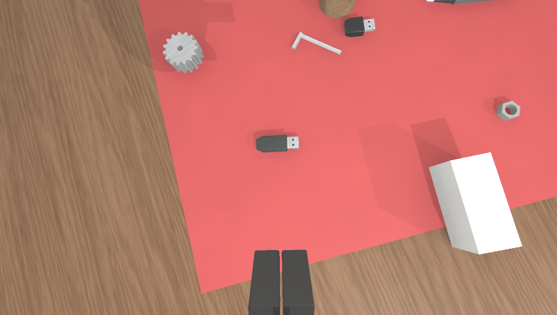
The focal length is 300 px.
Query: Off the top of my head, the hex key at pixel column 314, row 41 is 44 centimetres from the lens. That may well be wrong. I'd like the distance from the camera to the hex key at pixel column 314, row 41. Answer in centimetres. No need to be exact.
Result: 32 centimetres
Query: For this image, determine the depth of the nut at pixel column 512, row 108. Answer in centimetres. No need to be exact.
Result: 29 centimetres
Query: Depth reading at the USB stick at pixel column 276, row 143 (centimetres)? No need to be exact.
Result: 30 centimetres
